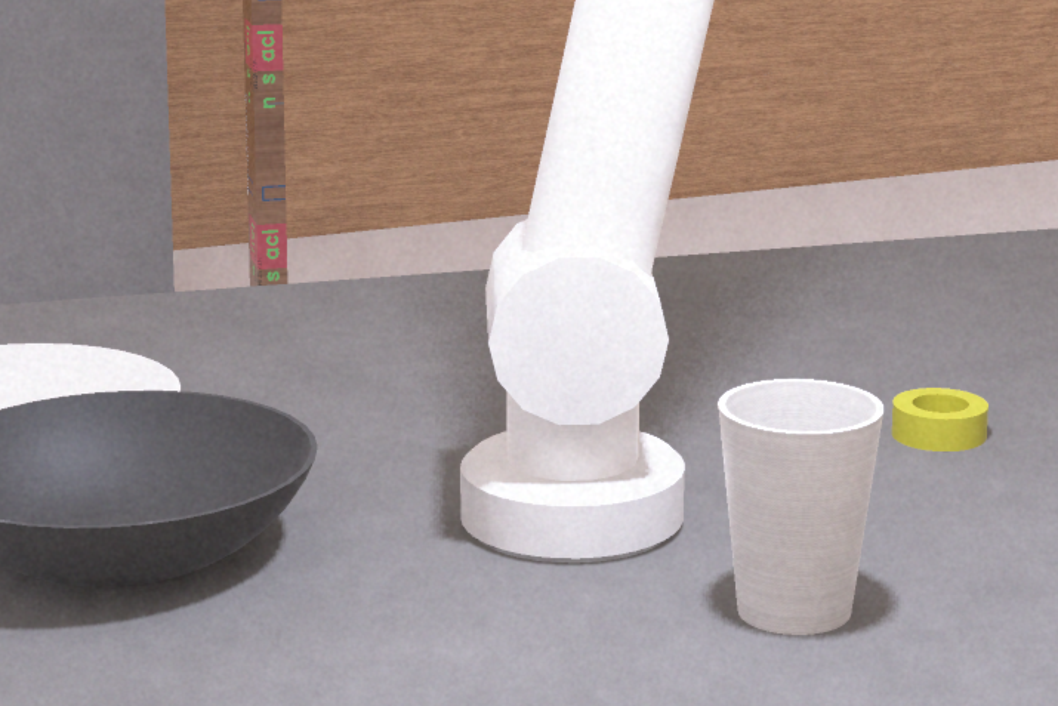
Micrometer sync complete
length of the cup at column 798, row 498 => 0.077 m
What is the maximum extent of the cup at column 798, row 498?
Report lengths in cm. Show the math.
Actual size: about 7.7 cm, as given
There's nothing to calculate: the length is 7.7 cm.
